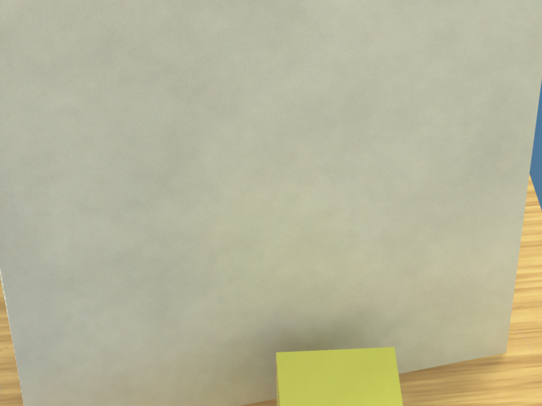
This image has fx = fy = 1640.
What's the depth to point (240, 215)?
~75 cm
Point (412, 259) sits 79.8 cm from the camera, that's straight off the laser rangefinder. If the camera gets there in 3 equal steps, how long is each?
26.6 cm
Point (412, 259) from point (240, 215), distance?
~9.9 cm
